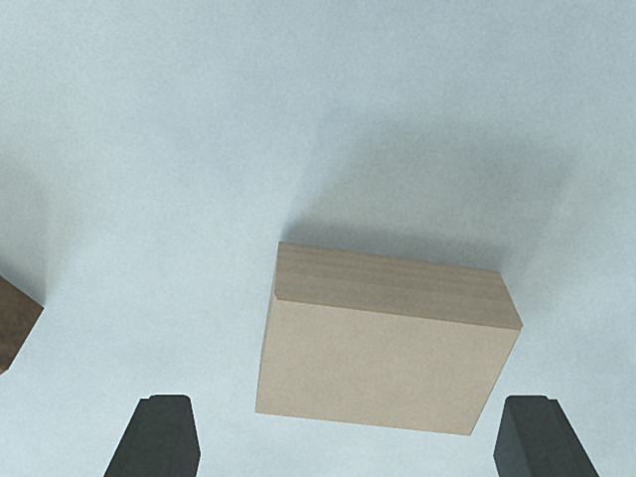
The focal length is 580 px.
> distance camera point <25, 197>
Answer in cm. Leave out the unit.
17.3
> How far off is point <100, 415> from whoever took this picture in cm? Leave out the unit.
22.6
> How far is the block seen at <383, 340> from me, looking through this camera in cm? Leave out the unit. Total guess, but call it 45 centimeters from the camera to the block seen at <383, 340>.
16.7
